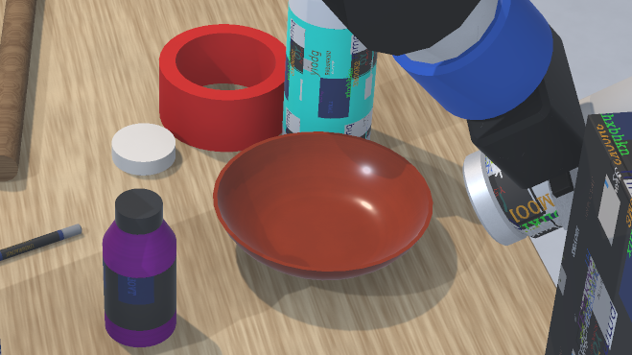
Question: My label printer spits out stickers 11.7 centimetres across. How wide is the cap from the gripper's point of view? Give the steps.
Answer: Distance from the camera ≈ 126.6 cm
Endpoints: (112, 149), (175, 149)
Size in pixels = 175 − 112 = 63 px
Focal length ≈ 1720 px
Physical size = distance from the camera × size in pixels / focal length = 126.6 × 63 / 1720 = 4.6 cm
